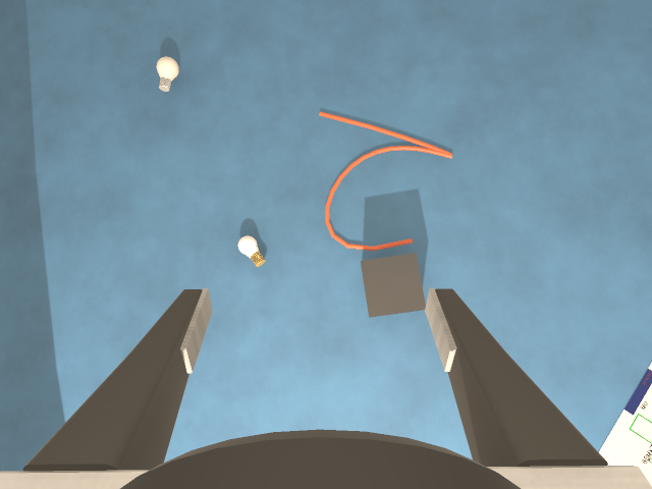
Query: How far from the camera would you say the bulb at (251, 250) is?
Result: Roughly 402 millimetres
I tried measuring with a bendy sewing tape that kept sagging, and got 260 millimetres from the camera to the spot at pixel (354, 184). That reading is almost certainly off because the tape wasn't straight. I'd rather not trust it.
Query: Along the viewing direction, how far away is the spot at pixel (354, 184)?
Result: Roughly 420 millimetres
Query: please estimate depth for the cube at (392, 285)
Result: Roughly 346 millimetres
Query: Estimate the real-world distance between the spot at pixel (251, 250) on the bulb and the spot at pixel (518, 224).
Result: Roughly 269 millimetres
